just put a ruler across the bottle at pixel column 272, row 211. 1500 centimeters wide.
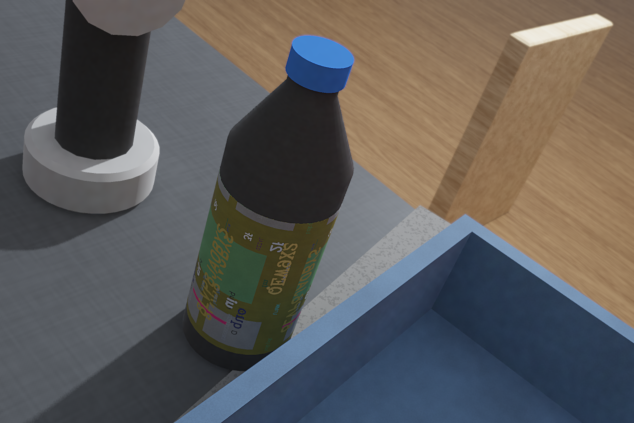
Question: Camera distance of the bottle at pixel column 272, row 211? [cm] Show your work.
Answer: 1500 centimeters can't be right, so I'll go by the picture.
Real size: about 6.4 cm
Endpoints: (216, 181), (333, 225)
Apparent size = sqrt((333 - 216)^2 + (225 - 181)^2) = 125 px
Focal length: about 750 px
Distance from the camera = focal length * real size / apparent size = 750 * 6.4 / 125 = 38.4 cm
